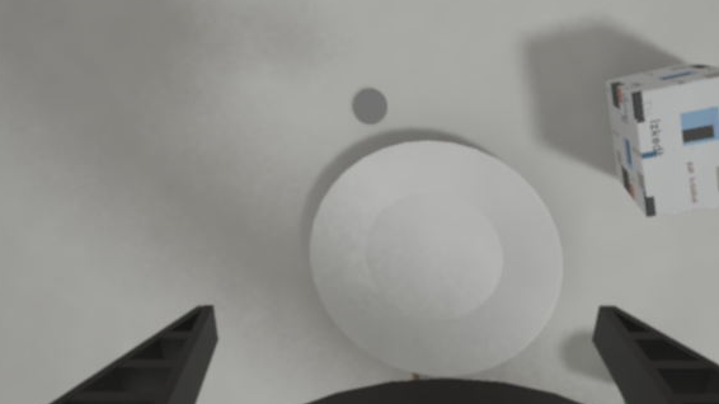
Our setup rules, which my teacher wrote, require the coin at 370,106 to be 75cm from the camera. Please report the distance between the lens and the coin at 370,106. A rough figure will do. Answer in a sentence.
The coin at 370,106 sits about 37cm away.
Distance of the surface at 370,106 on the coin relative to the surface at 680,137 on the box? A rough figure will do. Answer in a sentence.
They're about 18cm apart.
